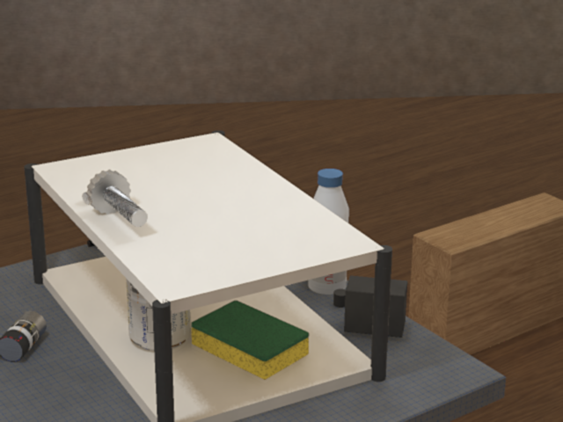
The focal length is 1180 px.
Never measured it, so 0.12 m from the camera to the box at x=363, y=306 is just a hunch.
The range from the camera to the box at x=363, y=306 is 1.37 m.
